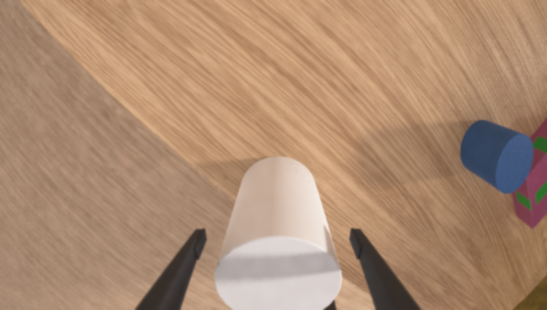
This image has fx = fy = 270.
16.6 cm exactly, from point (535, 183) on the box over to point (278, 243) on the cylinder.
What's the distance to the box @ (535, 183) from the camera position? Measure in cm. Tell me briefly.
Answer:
10.7 cm.
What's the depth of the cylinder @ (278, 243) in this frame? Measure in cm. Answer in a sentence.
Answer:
The camera is 6.6 cm from the cylinder @ (278, 243).
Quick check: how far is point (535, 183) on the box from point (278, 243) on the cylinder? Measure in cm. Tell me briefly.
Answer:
16.6 cm
